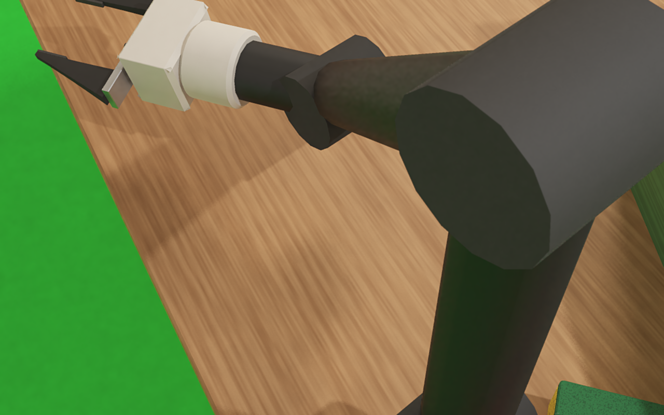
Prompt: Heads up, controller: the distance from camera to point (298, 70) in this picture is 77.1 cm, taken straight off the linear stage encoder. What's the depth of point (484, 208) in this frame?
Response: The depth is 30.8 cm.

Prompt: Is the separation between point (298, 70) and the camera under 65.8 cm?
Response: Nope.

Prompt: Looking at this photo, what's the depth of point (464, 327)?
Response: It's 41.3 cm away.

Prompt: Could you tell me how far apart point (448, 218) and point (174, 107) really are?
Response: Straight line: 57.6 cm.

